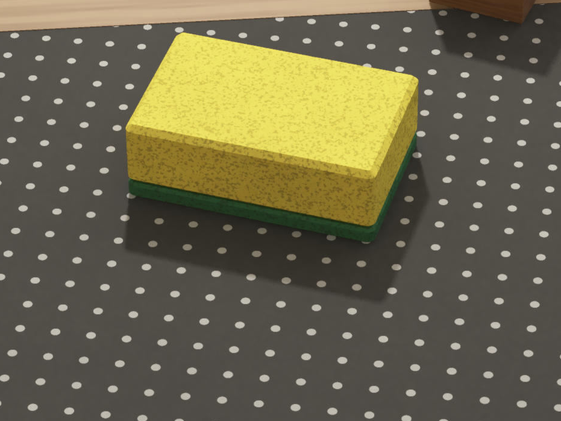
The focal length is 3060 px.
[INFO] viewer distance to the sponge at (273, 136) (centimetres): 100
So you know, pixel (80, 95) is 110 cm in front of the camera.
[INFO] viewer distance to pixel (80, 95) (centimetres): 110
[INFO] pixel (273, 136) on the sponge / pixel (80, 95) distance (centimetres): 10
